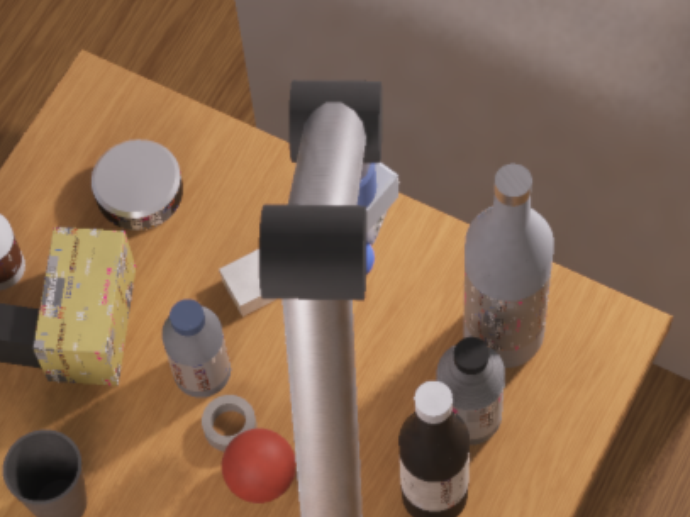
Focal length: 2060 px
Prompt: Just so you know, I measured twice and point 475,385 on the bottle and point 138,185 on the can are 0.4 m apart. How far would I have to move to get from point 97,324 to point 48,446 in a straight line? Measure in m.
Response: Straight line: 0.1 m.

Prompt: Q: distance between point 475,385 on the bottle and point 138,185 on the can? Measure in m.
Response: From what you told me, 0.4 m.

